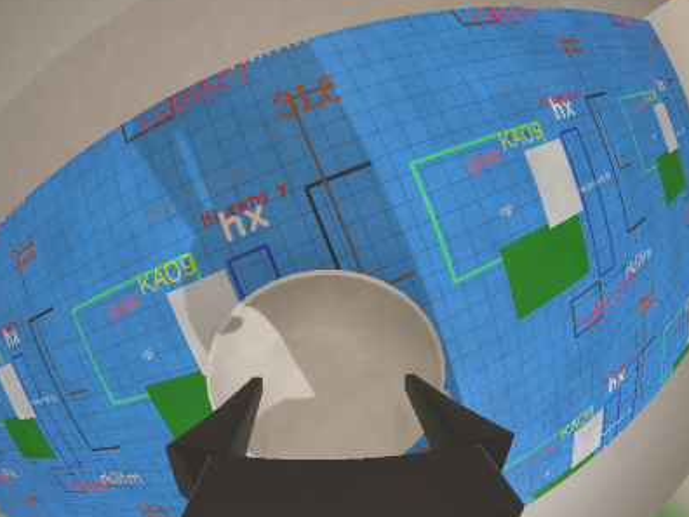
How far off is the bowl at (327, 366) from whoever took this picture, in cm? 21.6 centimetres
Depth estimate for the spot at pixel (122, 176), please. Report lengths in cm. 19.7 centimetres
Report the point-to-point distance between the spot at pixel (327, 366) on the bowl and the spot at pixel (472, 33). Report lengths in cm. 31.1 centimetres
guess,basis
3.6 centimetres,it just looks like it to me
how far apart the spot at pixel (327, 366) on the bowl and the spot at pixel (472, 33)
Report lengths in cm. 31.1 centimetres
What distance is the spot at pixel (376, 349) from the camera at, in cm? 21.7 centimetres
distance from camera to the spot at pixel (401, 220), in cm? 21.9 centimetres
